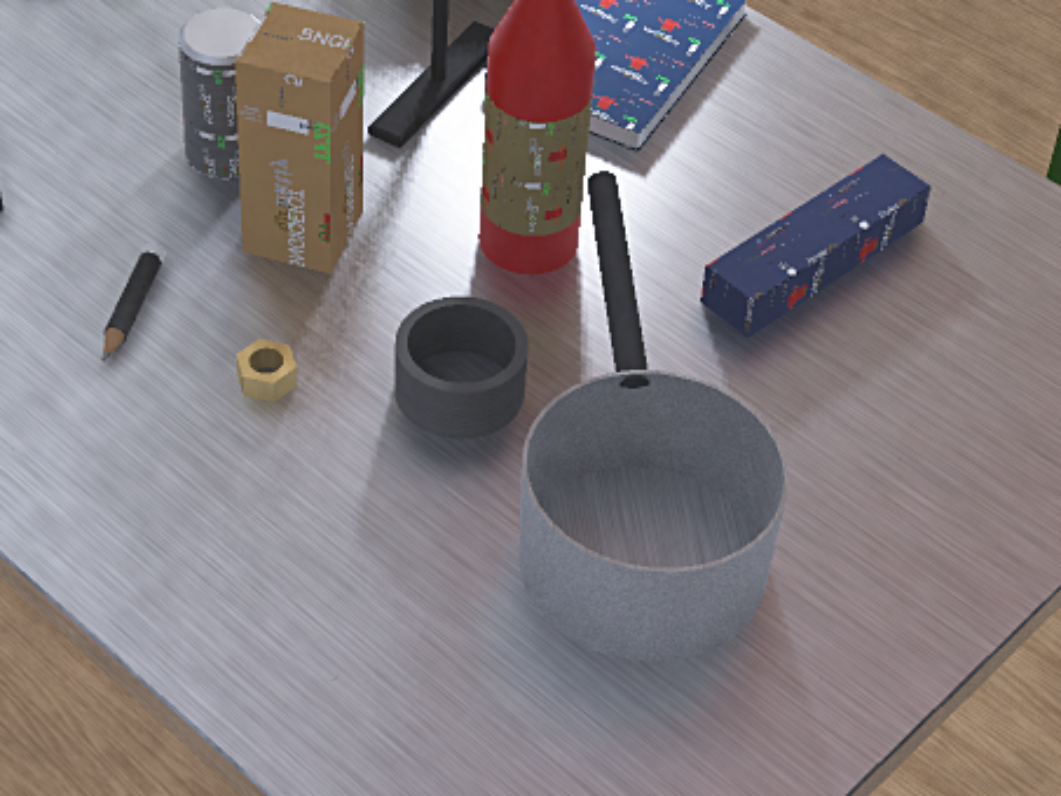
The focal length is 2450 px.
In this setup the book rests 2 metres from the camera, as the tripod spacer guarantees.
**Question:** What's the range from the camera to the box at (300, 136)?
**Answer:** 1.74 metres.

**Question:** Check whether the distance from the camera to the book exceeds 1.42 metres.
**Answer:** Yep.

